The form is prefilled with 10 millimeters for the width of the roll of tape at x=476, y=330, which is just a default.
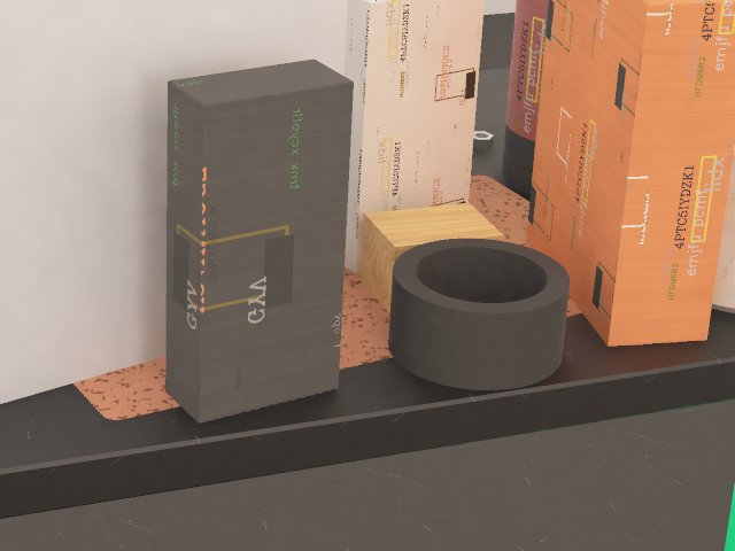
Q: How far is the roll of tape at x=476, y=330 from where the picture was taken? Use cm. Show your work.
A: Real size: about 9.9 cm
Edges: (391, 308), (565, 319)
Size in the image = sqrt((565 - 391)^2 + (319 - 308)^2) = 174 px
Focal length: about 1900 px
Depth = focal length * real size / size in the image = 1900 * 9.9 / 174 = 108.1 cm
